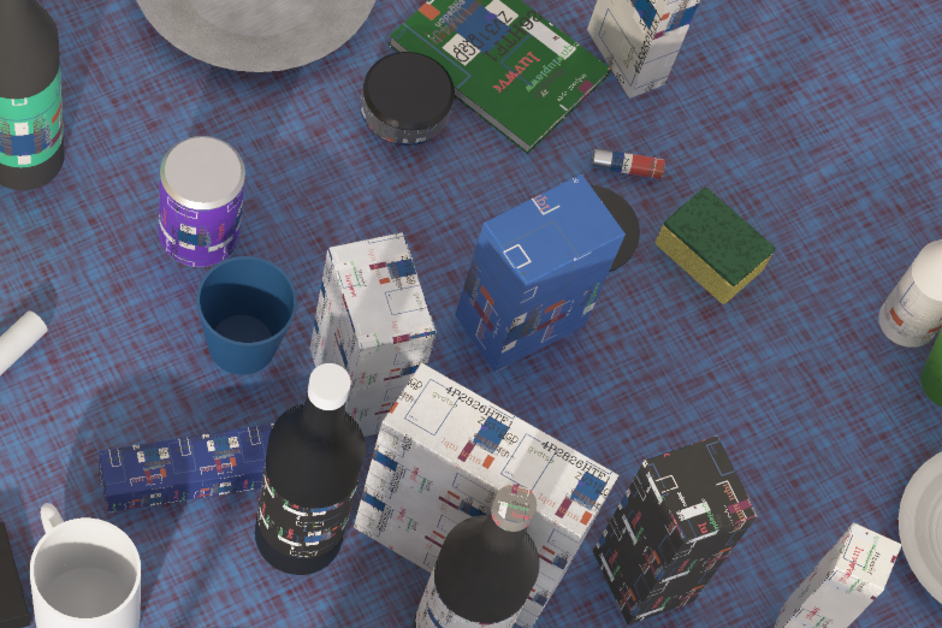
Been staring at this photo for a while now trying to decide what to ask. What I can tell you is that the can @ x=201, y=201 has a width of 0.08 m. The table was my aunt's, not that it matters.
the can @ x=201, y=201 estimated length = 0.13 m.
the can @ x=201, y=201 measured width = 0.08 m.
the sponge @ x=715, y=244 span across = 0.1 m.
